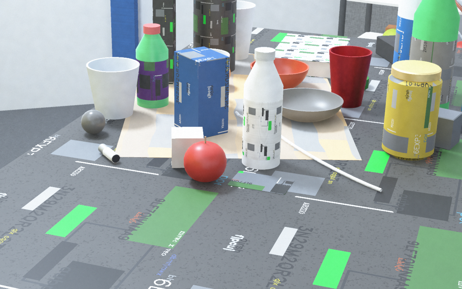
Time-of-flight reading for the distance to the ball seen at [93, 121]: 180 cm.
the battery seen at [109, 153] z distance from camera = 169 cm
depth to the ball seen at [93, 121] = 180 cm
